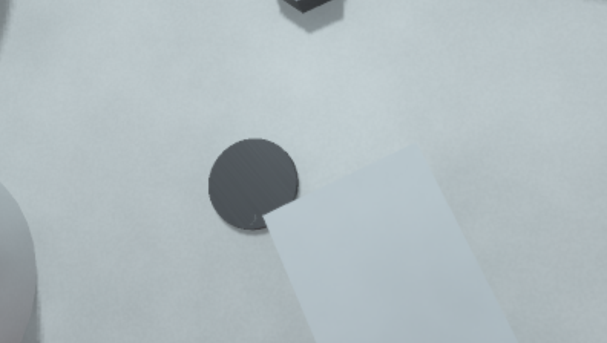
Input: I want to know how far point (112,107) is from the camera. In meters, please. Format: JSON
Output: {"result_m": 0.171}
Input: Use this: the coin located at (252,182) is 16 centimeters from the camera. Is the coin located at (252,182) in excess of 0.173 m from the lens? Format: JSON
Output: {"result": false}
